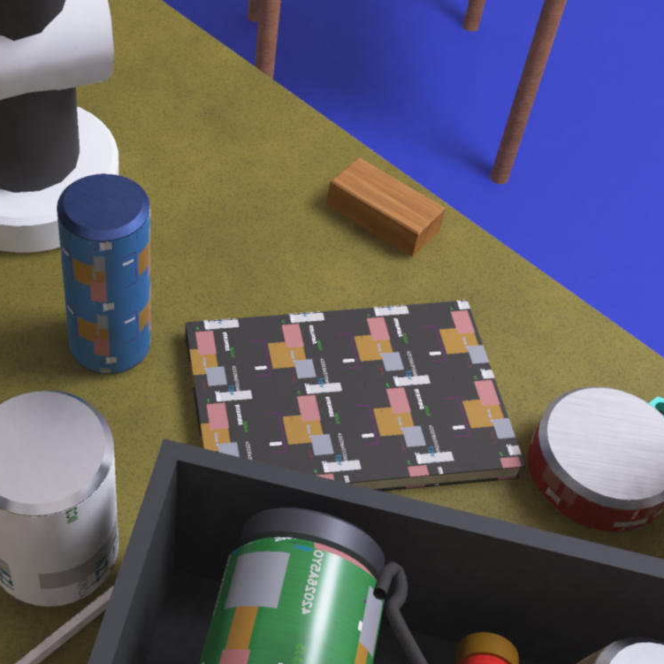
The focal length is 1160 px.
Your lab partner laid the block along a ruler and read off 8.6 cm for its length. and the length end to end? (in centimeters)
8.6 cm
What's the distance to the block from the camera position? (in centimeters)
86.7 cm
